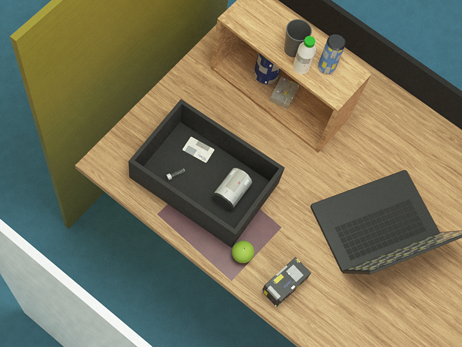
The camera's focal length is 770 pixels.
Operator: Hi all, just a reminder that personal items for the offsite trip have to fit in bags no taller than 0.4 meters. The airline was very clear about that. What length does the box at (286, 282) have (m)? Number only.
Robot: 0.14
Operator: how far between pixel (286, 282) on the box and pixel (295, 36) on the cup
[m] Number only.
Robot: 0.71
